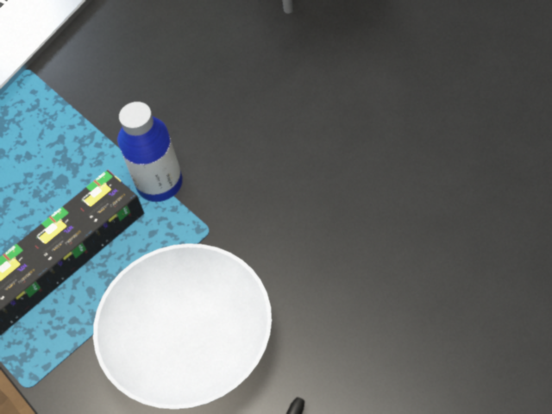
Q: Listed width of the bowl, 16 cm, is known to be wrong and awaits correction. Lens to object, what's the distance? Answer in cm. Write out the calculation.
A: Actual size ≈ 16.1 cm
Opposite edges: (94, 326), (270, 326)
Size in pixels = 270 − 94 = 176 px
Focal length ≈ 960 px
Depth = focal length × actual size / size in pixels = 960 × 16.1 / 176 = 87.8 cm
